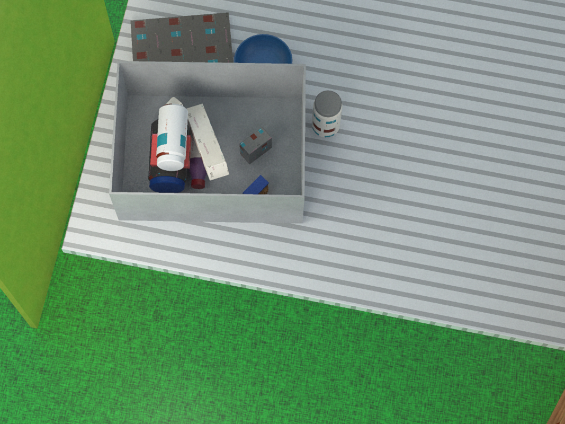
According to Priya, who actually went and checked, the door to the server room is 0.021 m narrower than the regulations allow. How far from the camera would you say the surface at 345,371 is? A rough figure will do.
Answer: I'd estimate 3.5 m.
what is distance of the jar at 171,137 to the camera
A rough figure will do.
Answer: Estimated at 2.6 m.
